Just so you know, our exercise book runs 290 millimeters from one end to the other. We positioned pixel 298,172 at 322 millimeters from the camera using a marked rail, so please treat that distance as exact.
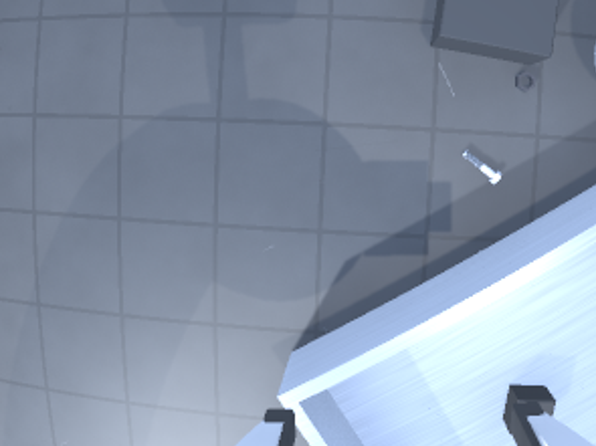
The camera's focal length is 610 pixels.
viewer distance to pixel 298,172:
322 millimeters
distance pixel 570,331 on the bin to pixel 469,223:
89 millimeters
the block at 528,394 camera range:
311 millimeters
